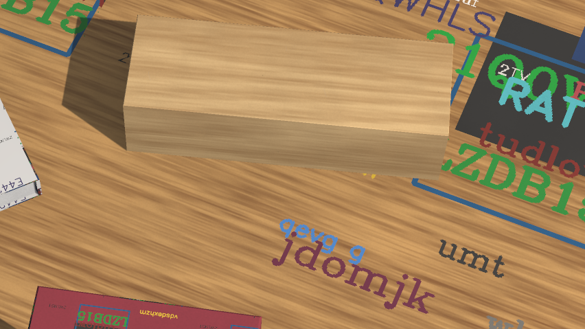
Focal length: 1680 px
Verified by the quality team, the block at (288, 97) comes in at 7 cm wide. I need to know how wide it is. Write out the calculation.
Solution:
True span ≈ 7.0 cm (as stated)
There's nothing to calculate: the width is 7.0 cm.
